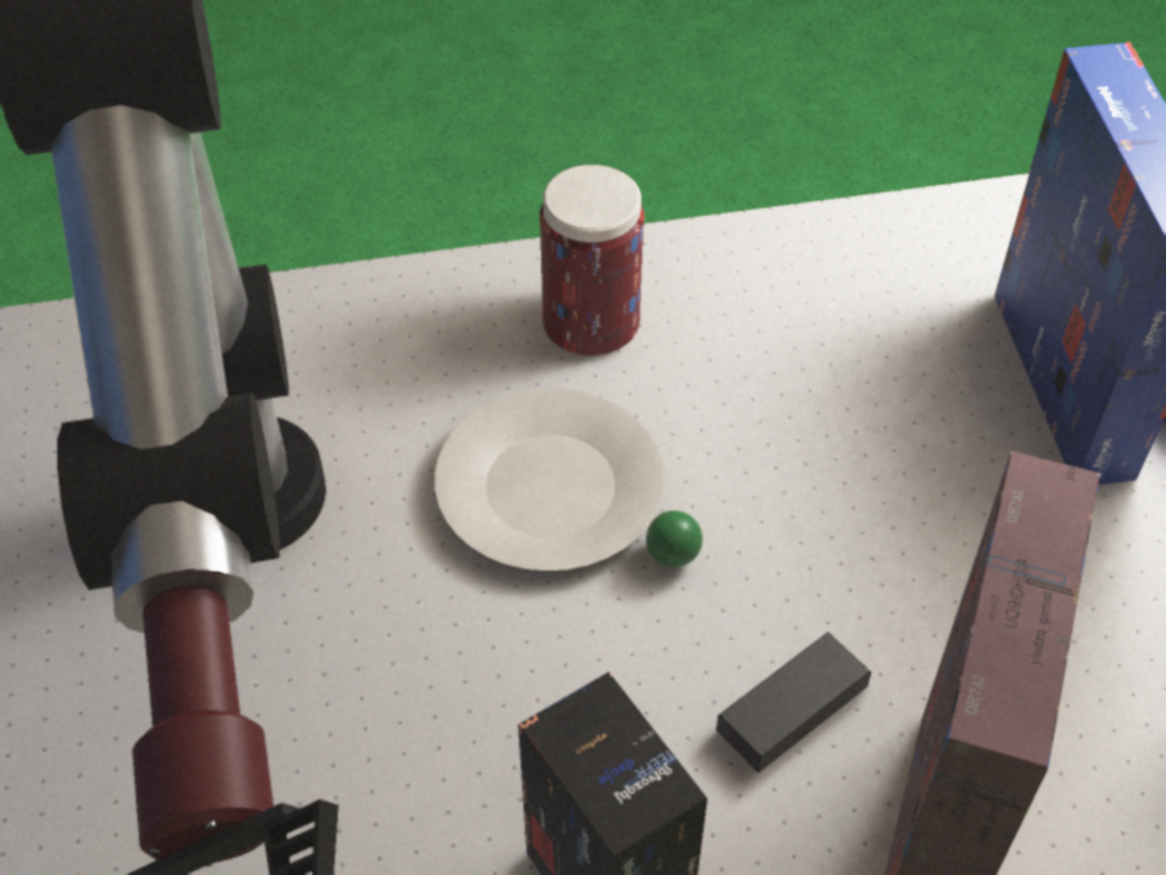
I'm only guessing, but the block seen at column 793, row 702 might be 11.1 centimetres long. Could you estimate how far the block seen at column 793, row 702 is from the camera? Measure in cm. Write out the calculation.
True size ≈ 10.9 cm
Edges: (734, 747), (851, 654)
Size in pixels = √((851 − 734)² + (747 − 654)²) = 149 px
Focal length ≈ 1570 px
Depth = focal length × true size ÷ size in pixels = 1570 × 10.9 ÷ 149 = 114.9 cm
